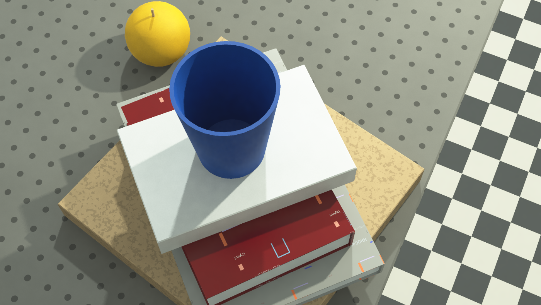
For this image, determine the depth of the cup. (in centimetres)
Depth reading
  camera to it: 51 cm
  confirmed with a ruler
51 cm.

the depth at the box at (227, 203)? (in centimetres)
Approx. 50 cm.

